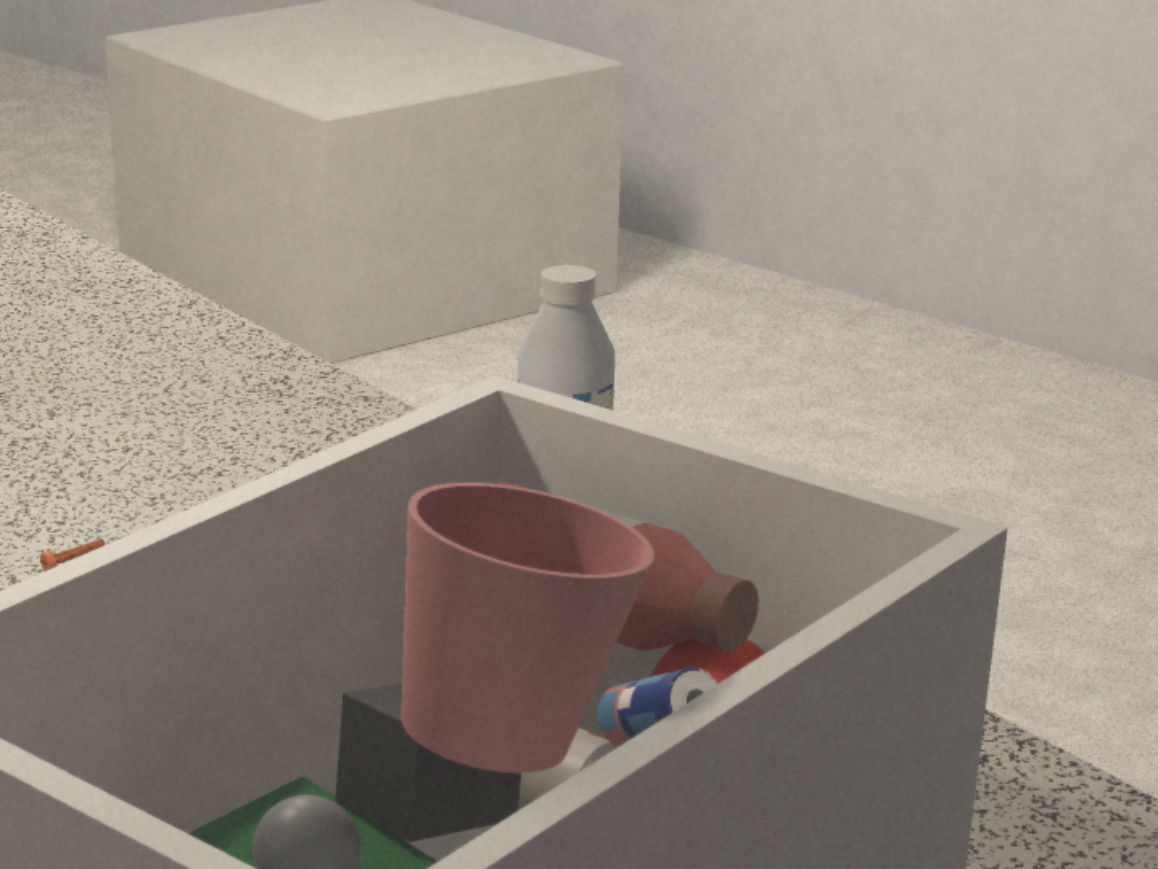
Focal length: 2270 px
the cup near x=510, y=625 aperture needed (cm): 7
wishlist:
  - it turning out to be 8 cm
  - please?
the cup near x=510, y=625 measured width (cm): 7
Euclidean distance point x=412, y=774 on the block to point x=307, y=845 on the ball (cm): 6
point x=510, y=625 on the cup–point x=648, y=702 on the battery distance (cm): 11
